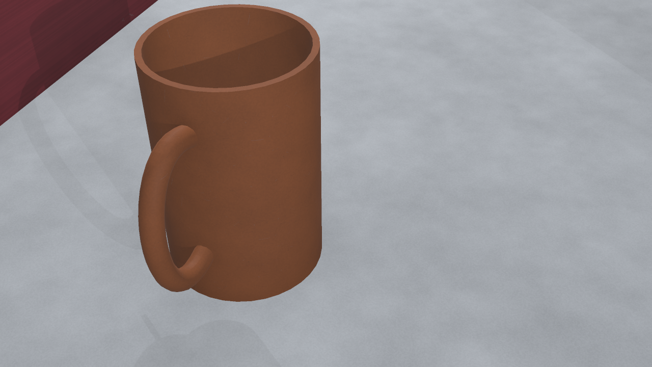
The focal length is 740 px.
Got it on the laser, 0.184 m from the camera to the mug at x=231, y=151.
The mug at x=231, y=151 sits 0.184 m from the camera.
